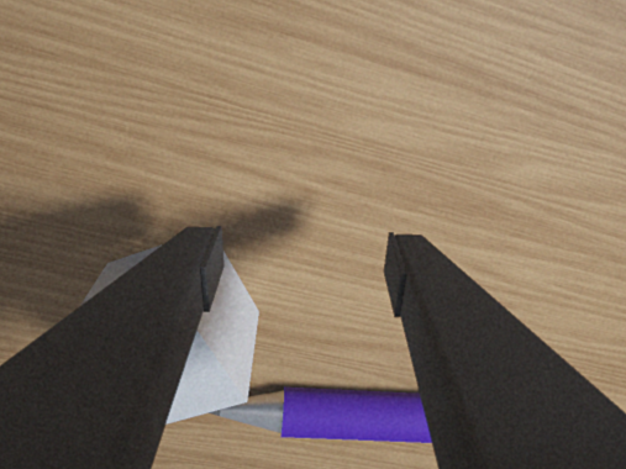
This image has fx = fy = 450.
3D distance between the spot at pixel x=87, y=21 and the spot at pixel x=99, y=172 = 40 millimetres.
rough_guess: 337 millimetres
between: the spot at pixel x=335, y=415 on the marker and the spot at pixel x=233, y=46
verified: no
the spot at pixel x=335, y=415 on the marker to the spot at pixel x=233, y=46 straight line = 126 millimetres.
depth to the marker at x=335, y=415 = 163 millimetres.
